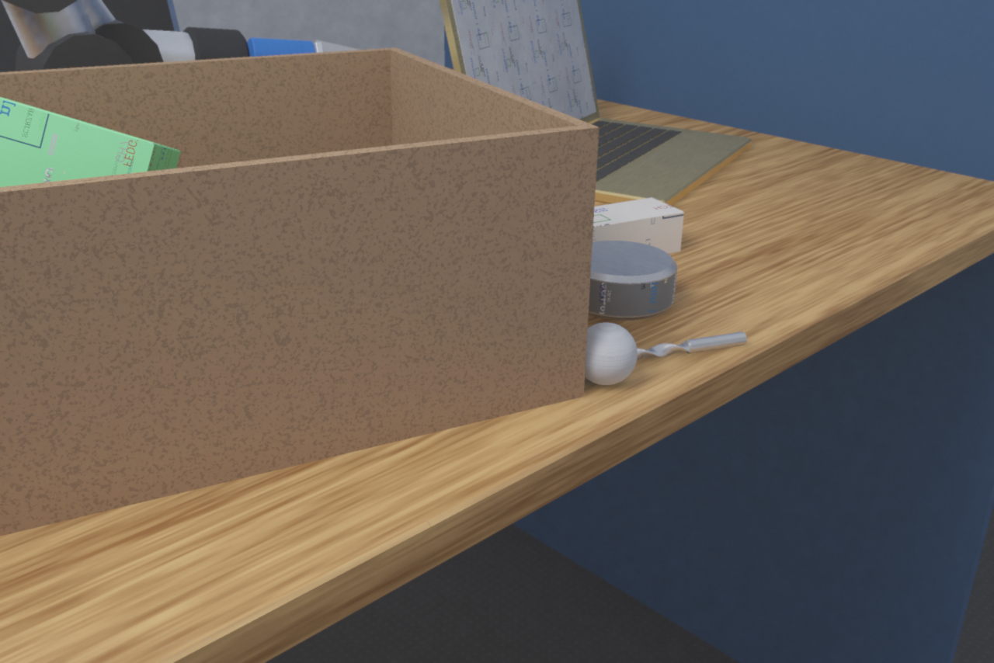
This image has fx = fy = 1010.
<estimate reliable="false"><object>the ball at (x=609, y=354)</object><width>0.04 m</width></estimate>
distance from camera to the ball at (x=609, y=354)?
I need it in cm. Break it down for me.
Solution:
Physical size ≈ 3.2 cm
Edge pixels: (586, 352), (637, 355)
Apparent size = √((637 − 586)² + (355 − 352)²) = 51 px
Depth = focal length × physical size / apparent size = 1010 × 3.2 / 51 = 63.4 cm
